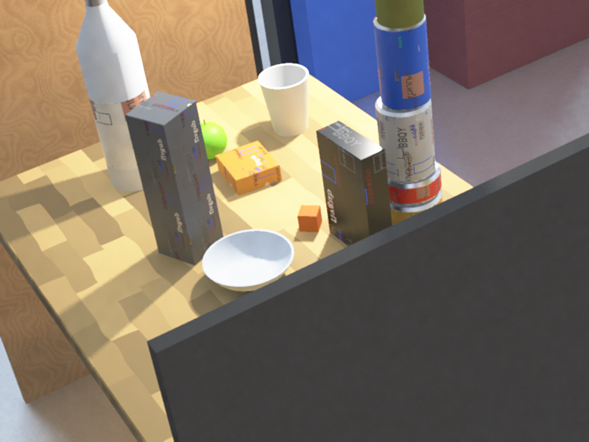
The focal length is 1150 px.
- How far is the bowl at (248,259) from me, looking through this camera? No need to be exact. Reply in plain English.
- The camera is 5 ft from the bowl at (248,259).
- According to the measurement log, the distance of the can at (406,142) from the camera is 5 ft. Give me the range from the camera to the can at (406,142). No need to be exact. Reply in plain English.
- Depth: 5 ft.
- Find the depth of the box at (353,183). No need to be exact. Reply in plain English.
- It's 5 ft away.
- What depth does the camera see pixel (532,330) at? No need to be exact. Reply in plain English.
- The depth is 4 ft.
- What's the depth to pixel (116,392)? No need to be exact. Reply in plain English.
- That's 5 ft.
